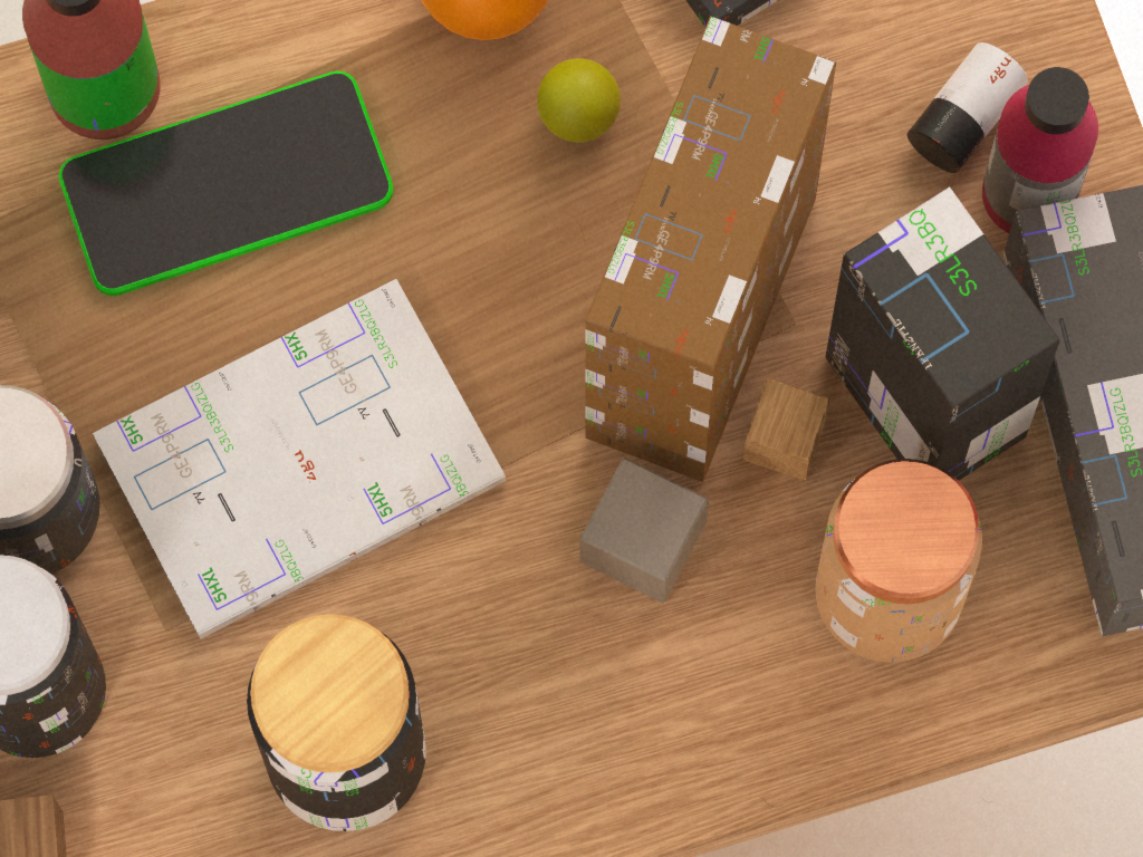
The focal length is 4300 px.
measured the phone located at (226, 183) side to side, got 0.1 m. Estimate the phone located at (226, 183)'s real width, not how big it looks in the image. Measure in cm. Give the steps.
Actual size ≈ 10.0 cm (given)
There's nothing to calculate: the width is 10.0 cm.
